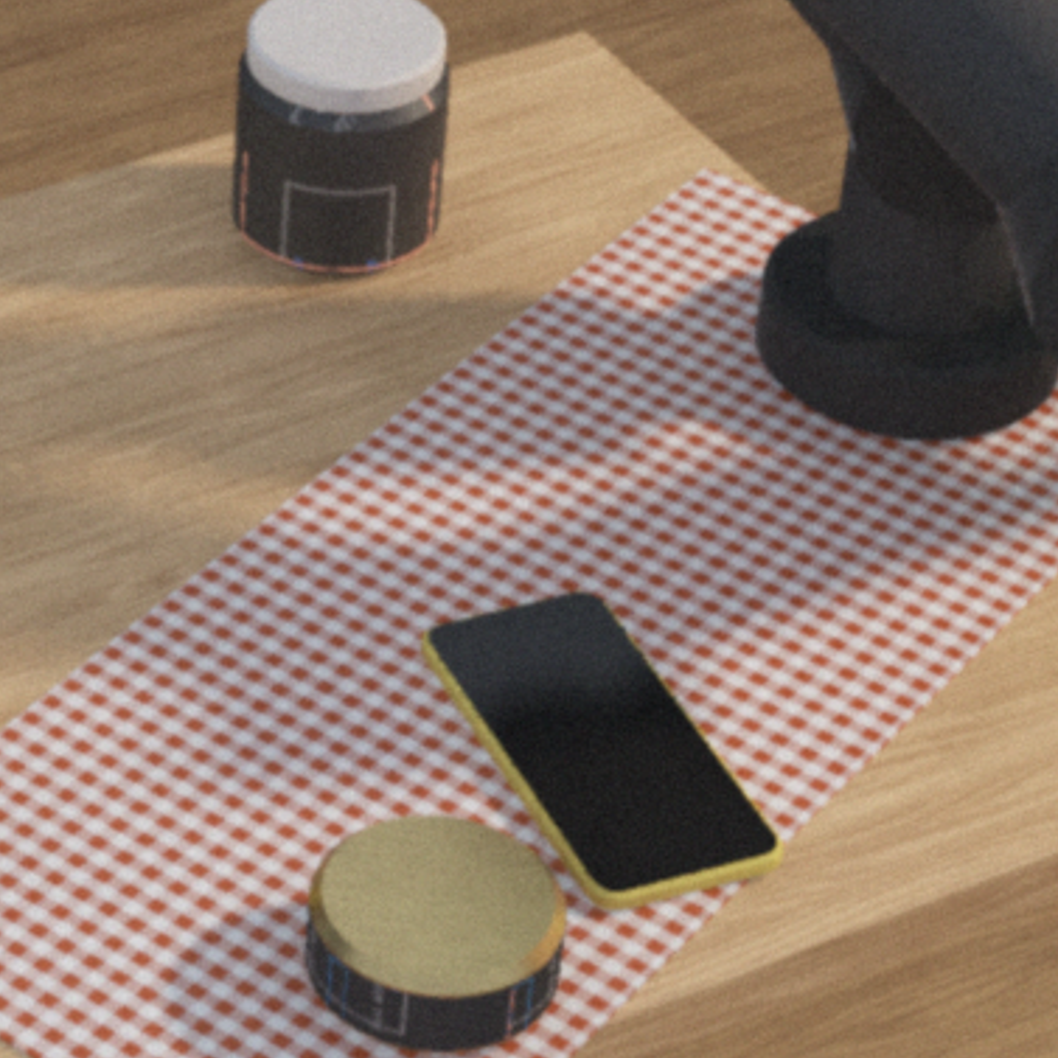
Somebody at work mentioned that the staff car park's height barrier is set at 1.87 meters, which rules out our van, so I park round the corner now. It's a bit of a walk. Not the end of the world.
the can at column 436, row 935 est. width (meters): 0.08
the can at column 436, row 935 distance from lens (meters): 1.44
